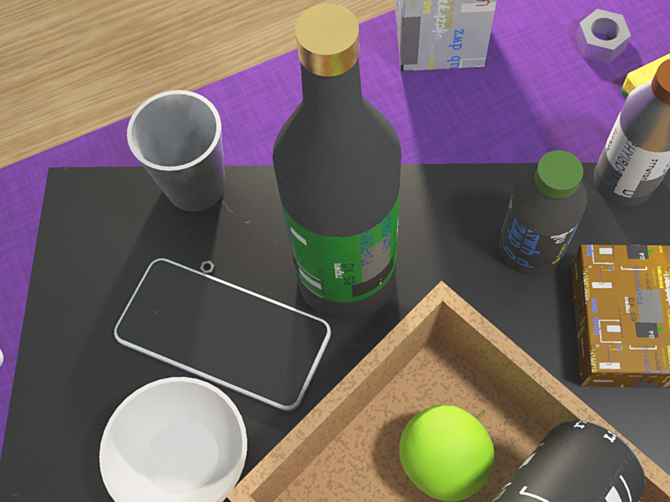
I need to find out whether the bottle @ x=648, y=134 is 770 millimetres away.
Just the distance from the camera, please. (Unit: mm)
615 millimetres
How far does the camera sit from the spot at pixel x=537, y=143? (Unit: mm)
733 millimetres
